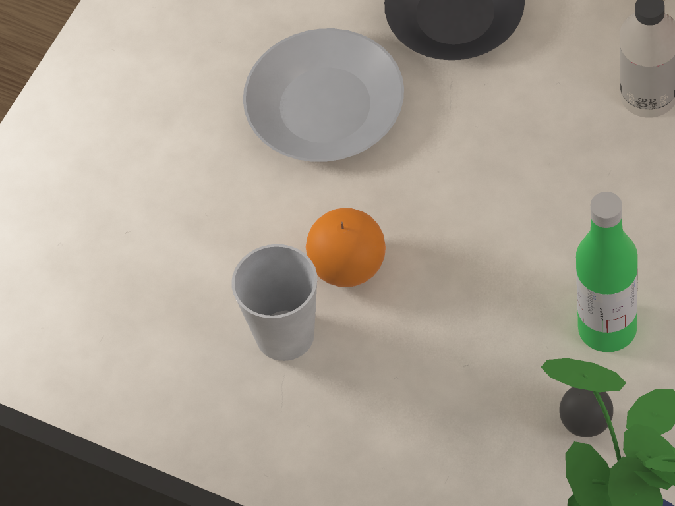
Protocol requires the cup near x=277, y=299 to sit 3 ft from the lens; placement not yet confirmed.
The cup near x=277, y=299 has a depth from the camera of 10 ft.
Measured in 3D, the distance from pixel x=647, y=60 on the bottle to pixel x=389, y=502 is 2 ft.
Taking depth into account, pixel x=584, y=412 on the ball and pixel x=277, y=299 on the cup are 1 ft apart.
